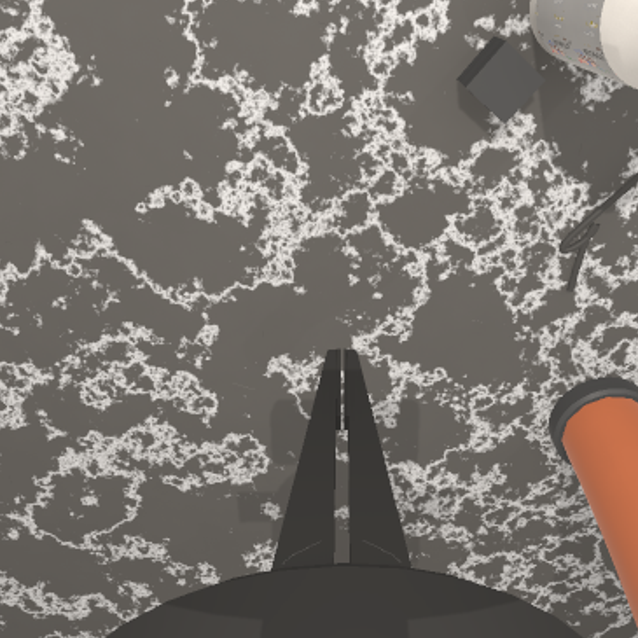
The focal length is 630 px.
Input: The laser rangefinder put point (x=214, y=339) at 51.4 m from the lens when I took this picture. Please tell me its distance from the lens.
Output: I think there's been a mix-up: it looks like 51.4 centimetres, not 51.4 m.
